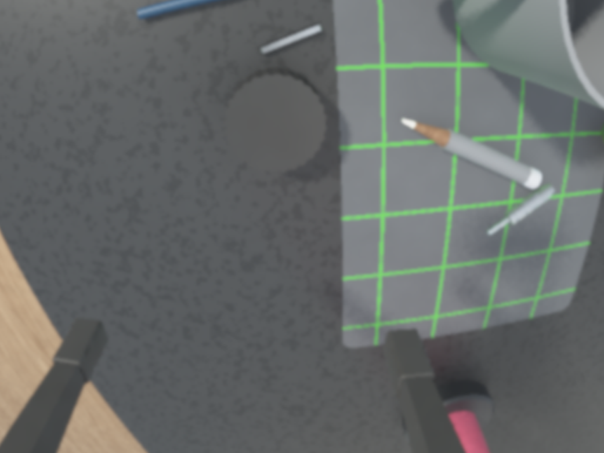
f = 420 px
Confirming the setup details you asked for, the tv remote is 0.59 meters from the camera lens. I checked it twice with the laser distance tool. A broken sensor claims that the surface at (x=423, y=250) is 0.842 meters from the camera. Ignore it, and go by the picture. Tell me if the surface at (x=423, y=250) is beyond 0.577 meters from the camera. nope
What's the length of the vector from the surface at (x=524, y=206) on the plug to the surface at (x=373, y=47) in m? ~0.146 meters
